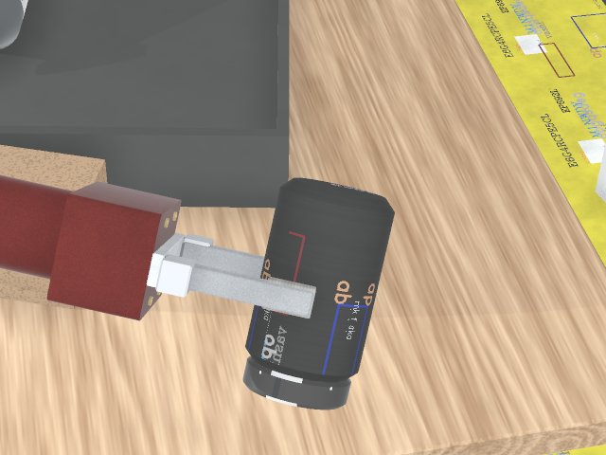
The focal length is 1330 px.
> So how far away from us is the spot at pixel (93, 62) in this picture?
1265 mm.
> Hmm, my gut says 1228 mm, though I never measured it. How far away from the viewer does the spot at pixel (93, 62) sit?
1265 mm.
